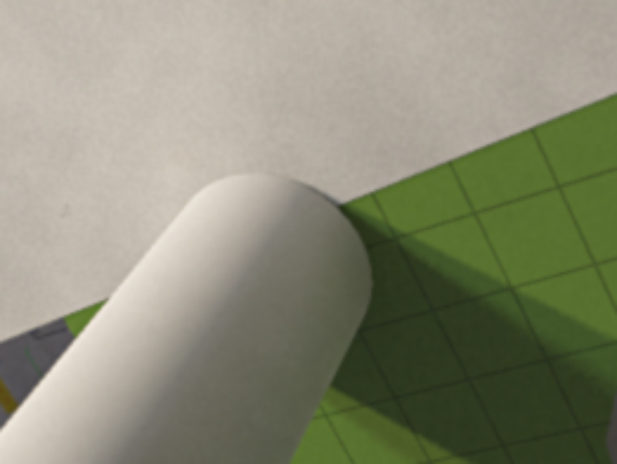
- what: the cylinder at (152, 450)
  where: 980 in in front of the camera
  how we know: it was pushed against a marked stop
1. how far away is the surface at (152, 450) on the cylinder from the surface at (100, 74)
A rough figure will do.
3 in
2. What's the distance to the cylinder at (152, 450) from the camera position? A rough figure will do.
I think there's been a mix-up: it looks like 7 in, not 980 in.
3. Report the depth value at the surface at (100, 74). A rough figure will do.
9 in
